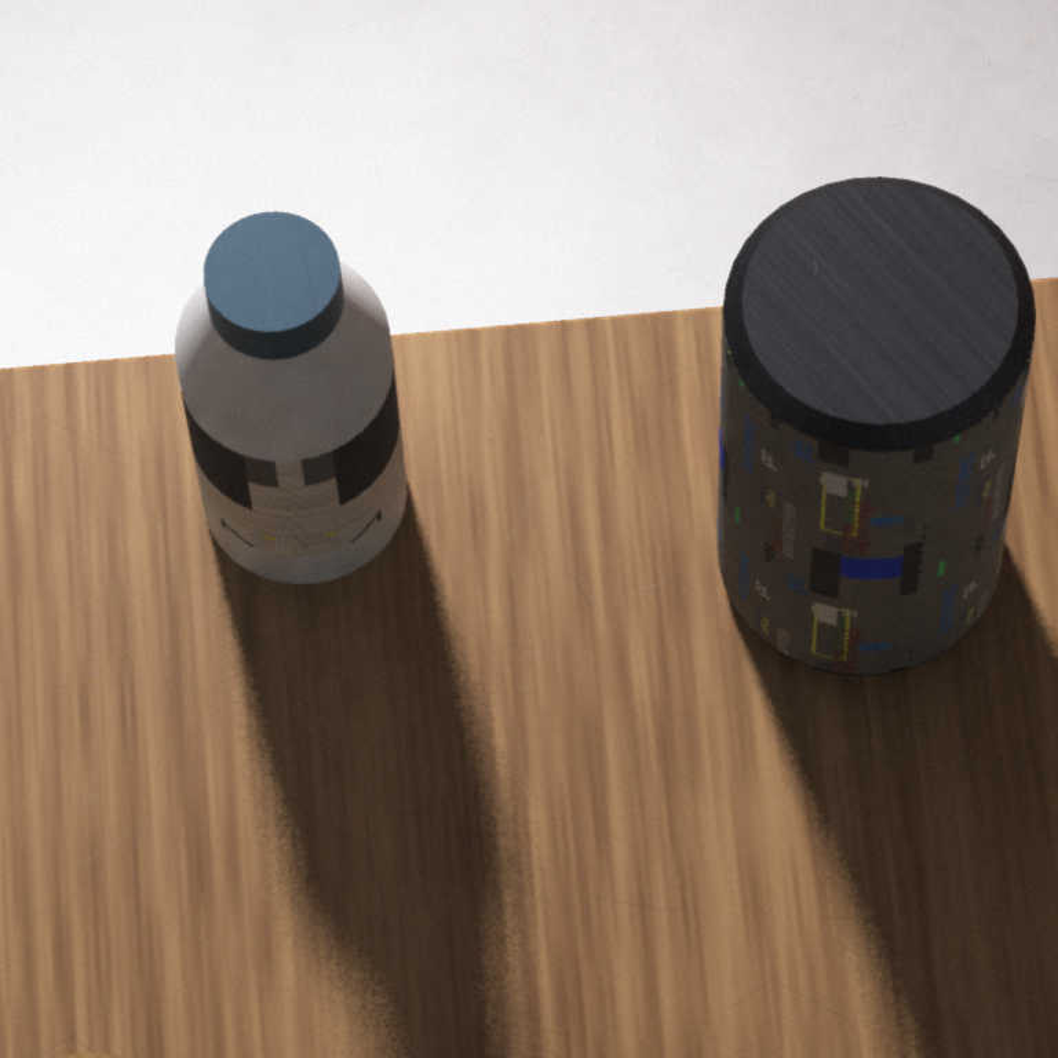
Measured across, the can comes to 6.5 centimetres.
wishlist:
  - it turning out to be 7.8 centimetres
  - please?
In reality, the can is 6.5 centimetres wide.
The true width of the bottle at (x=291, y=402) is 4.7 centimetres.
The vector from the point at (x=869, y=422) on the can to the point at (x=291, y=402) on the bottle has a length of 13.3 centimetres.
